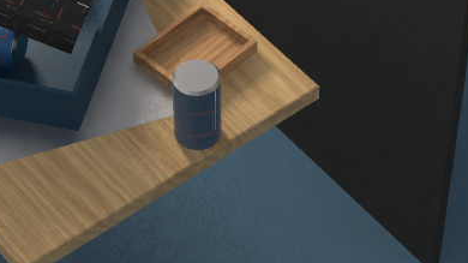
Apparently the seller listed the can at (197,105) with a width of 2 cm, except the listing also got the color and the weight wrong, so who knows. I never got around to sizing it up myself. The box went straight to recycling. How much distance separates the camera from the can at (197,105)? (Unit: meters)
2.42
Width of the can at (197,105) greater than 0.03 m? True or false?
True.
